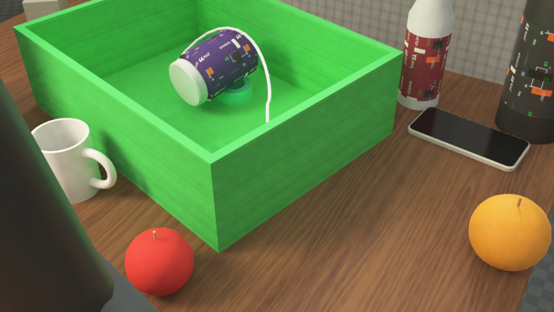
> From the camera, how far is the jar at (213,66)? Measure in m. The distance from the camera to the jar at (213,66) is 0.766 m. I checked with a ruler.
0.766
